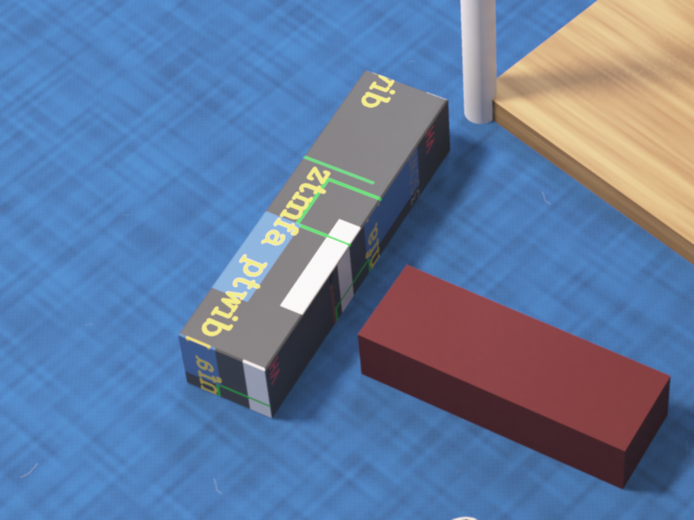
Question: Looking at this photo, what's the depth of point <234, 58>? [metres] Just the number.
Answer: 1.253

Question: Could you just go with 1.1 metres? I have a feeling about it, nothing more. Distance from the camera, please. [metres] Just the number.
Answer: 1.253

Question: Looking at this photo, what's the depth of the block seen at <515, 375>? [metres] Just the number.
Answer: 1.085

